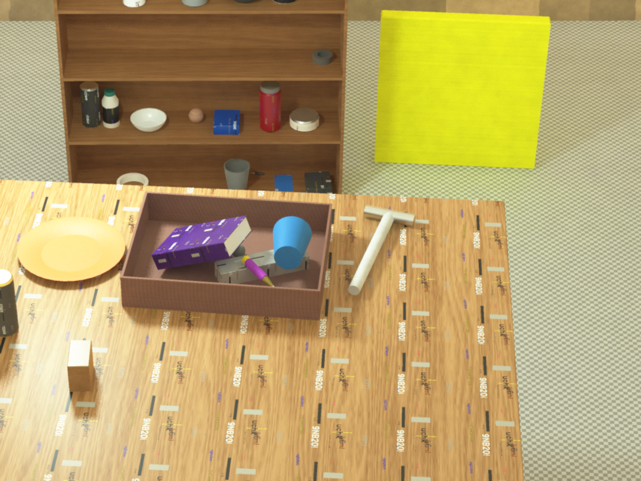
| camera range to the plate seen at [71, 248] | 11.7 ft |
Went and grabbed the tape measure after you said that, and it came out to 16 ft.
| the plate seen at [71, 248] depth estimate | 16 ft |
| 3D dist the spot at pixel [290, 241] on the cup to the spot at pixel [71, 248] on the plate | 2.2 ft |
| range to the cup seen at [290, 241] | 15.3 ft |
